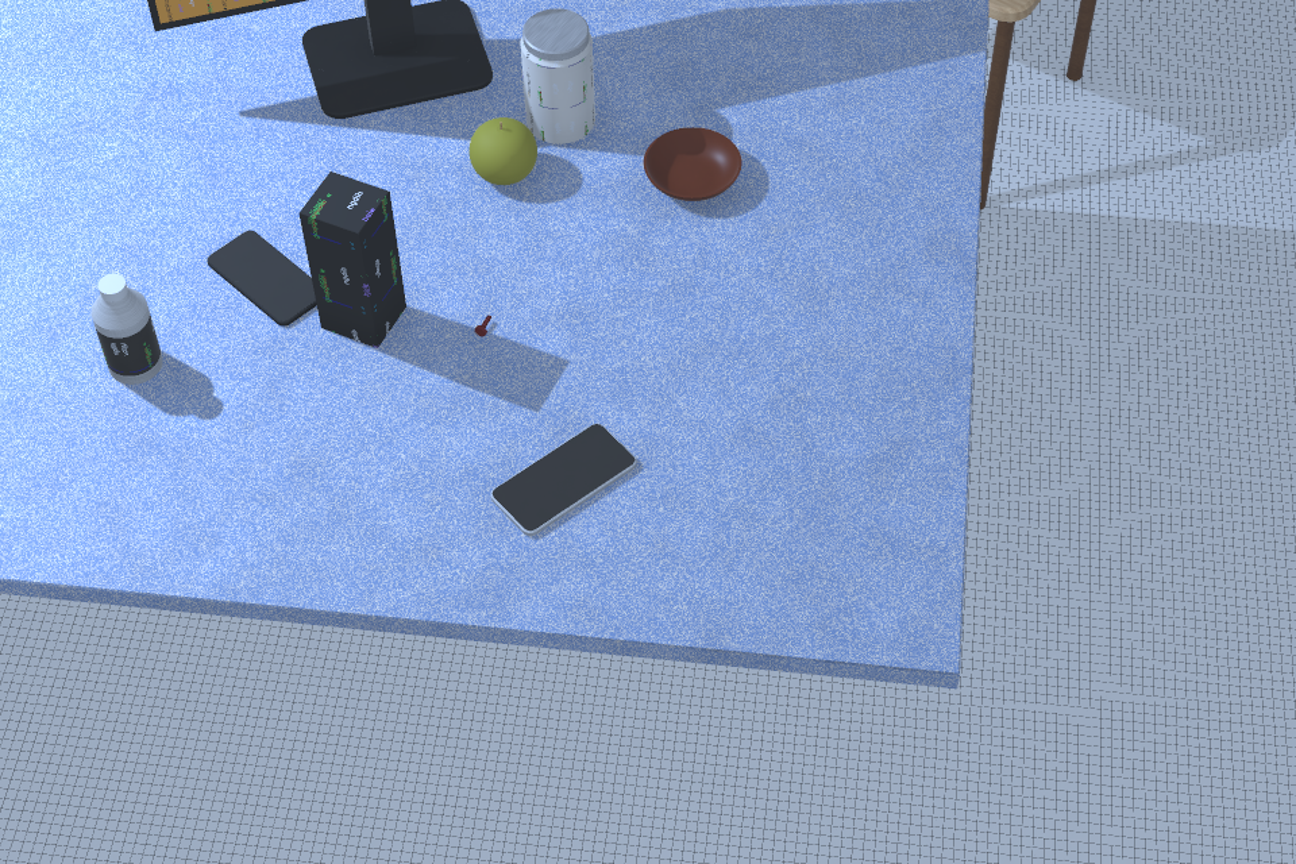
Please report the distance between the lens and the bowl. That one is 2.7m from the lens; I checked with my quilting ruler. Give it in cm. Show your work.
Depth ≈ 270.0 cm (as stated)
There's nothing to calculate: the depth is 270.0 cm.
